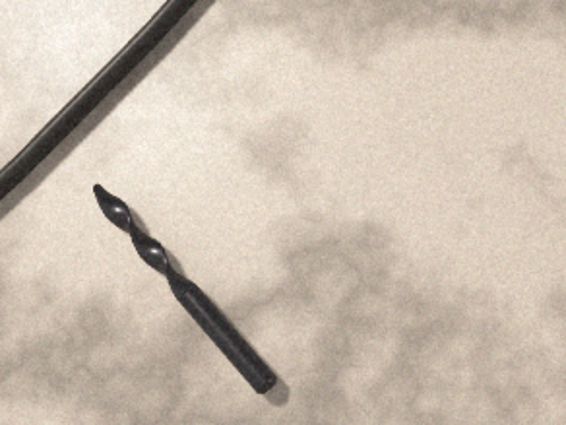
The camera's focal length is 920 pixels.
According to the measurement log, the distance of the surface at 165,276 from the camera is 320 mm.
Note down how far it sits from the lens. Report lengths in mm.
320

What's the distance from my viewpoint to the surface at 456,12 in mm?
317

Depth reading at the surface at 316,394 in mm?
294

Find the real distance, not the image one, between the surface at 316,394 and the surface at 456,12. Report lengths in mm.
138

